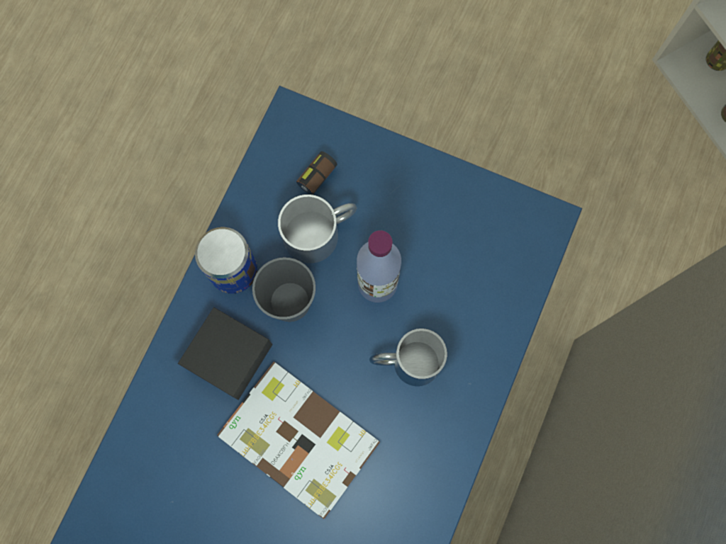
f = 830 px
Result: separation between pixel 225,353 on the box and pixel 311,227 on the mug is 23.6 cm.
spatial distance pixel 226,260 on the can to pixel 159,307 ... 103.1 cm.
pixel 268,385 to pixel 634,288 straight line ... 125.3 cm.
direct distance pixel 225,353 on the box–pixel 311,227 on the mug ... 23.6 cm.
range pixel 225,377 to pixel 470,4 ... 153.6 cm.
